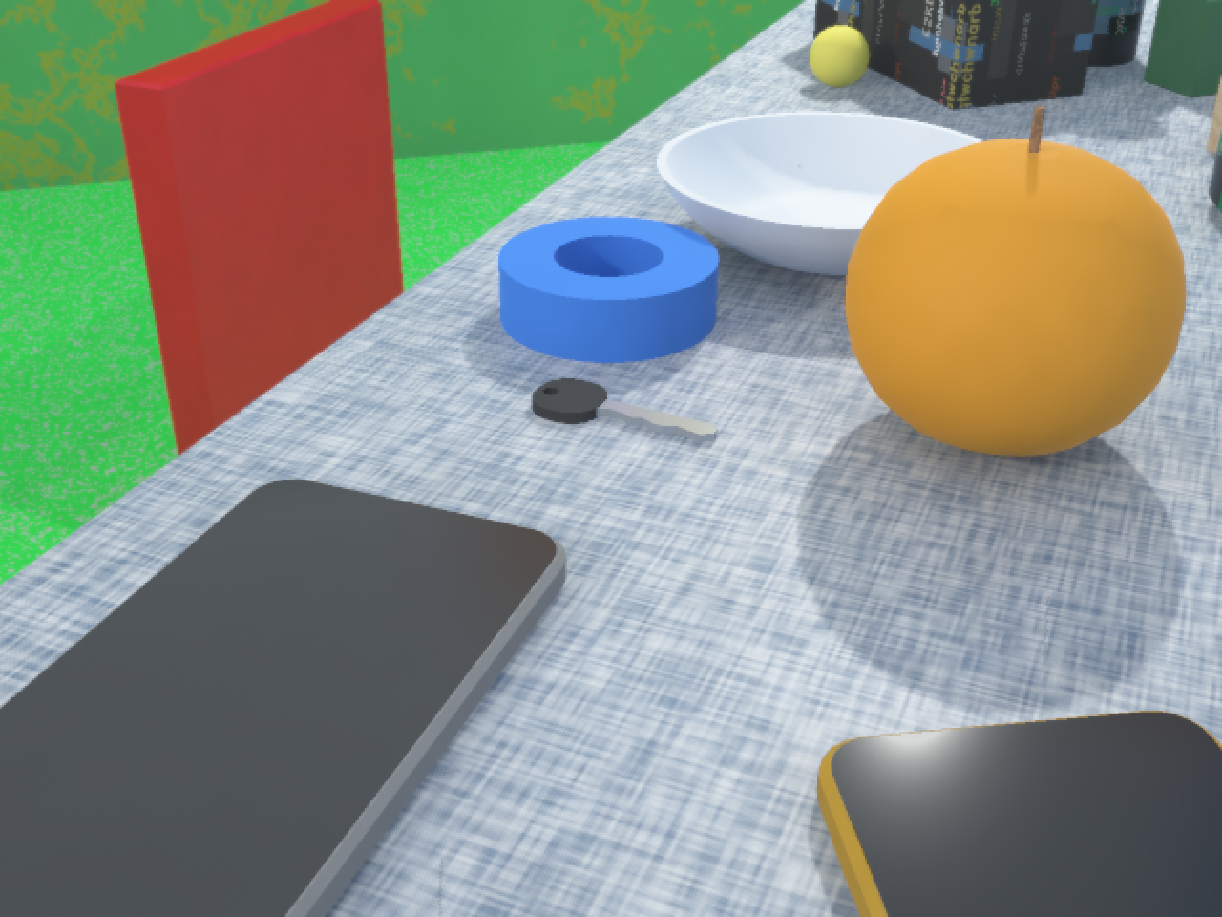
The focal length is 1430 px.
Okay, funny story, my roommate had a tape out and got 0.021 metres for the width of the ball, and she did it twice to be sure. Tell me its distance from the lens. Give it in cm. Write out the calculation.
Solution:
True span = 2.1 cm (given)
Opposite edges: (810, 56), (867, 56)
Apparent span = 867 - 810 = 57 px
Depth = focal length · true span / apparent span = 1430 · 2.1 / 57 = 52.7 cm
